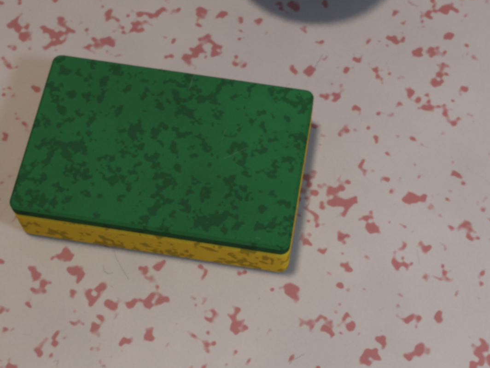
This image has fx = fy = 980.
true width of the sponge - 6.7 centimeters.
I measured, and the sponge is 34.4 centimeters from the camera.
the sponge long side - 9.8 centimeters.
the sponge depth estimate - 34.4 centimeters.
